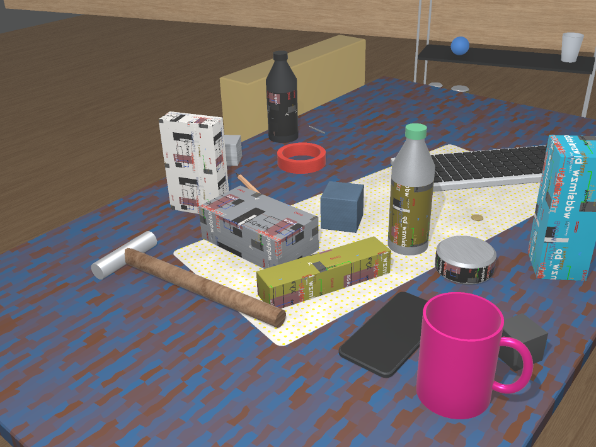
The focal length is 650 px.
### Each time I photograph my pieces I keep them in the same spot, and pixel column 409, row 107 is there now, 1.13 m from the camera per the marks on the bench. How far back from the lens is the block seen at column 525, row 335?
0.559 m

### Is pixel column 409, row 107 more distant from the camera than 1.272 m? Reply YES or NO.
NO

